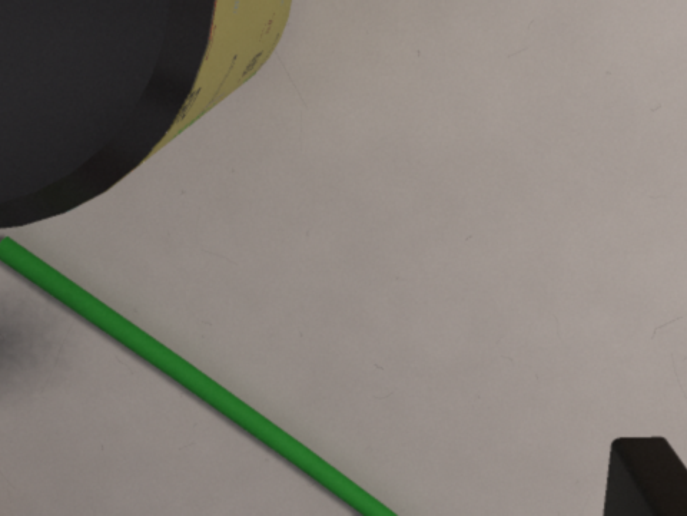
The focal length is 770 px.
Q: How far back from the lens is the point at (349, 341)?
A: I'd estimate 23.1 cm.
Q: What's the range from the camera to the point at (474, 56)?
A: The camera is 20.4 cm from the point at (474, 56).
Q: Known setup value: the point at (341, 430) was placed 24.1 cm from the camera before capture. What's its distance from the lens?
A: It's 24.1 cm, as stated.
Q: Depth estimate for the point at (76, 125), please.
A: That's 8.9 cm.
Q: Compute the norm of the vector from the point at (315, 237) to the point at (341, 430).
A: I get 6.4 cm.
